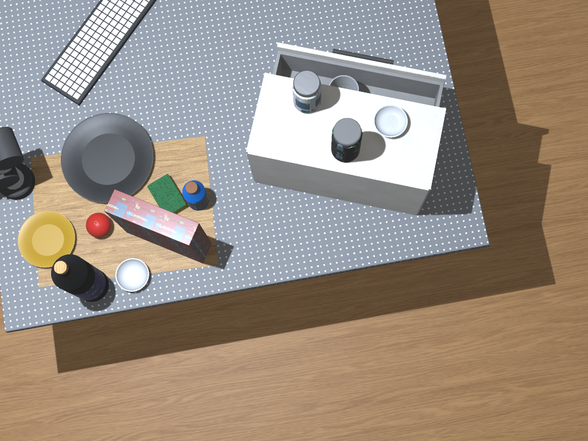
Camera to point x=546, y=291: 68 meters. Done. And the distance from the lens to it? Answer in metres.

68 meters can't be right. It looks like about 3.05 meters.

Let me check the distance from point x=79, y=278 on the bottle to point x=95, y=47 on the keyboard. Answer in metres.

0.72 meters

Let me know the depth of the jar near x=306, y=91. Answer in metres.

2.11 meters

